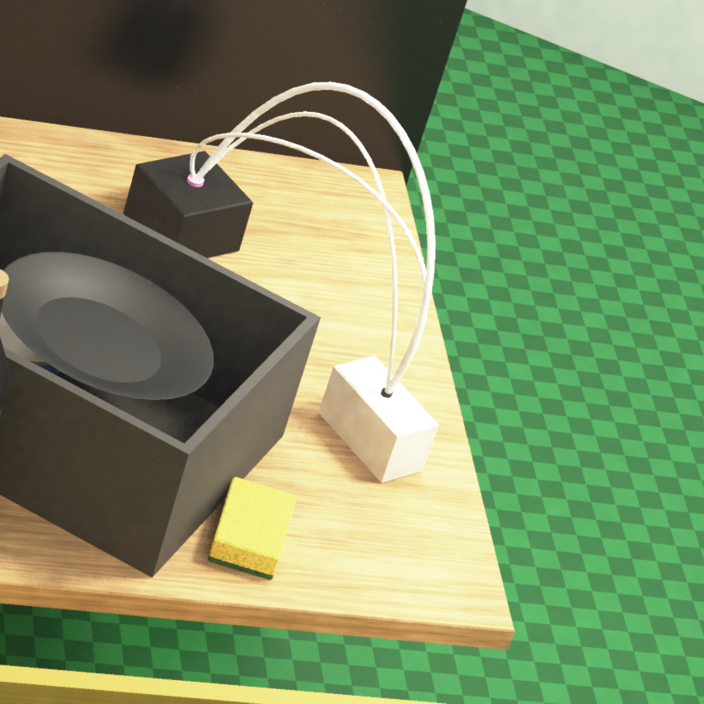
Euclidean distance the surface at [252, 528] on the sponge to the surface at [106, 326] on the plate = 27 cm
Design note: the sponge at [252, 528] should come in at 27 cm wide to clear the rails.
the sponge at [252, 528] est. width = 7 cm
